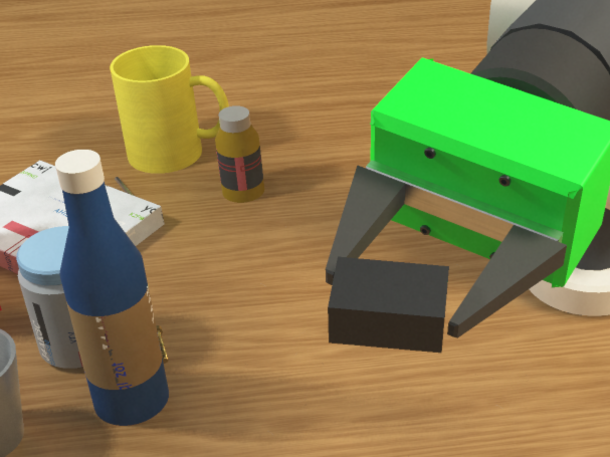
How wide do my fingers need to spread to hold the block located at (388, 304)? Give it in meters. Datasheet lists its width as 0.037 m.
0.037 m.

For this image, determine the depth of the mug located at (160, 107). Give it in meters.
0.96 m.

